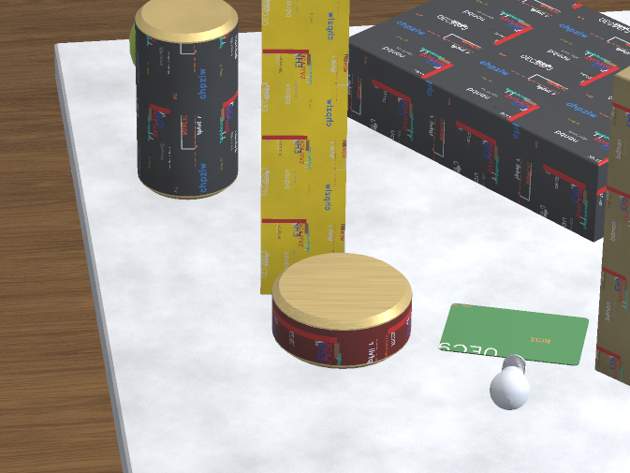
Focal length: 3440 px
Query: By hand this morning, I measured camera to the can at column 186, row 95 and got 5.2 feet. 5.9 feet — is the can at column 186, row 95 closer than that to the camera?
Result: yes
